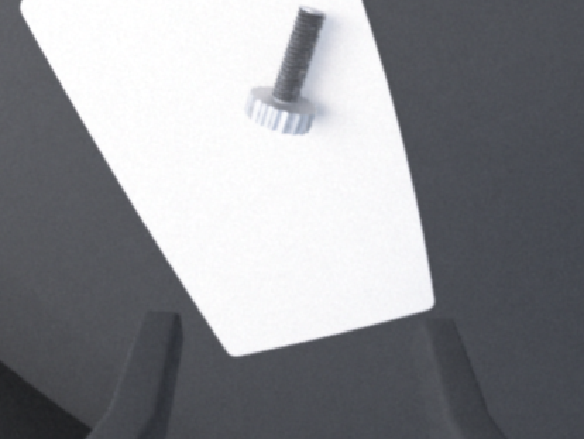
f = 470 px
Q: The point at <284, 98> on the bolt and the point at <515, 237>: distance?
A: 26.5 centimetres
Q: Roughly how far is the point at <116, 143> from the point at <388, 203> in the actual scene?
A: 22.8 centimetres
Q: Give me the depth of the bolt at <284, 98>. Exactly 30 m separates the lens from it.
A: It looks closer to 30 centimetres, so I'd double-check that 30 m.
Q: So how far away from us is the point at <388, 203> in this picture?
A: 38.7 centimetres
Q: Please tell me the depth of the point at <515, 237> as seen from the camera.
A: 41.3 centimetres
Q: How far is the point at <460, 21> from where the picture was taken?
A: 30.2 centimetres
